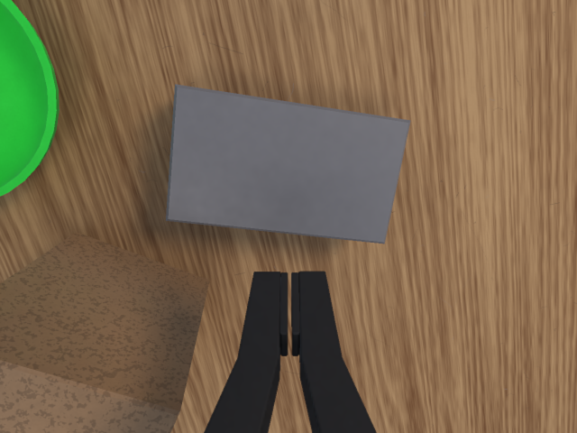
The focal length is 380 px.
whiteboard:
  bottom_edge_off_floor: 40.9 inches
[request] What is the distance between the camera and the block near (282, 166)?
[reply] The block near (282, 166) sits about 6 inches away.
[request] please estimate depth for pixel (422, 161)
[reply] That's 7.6 inches.
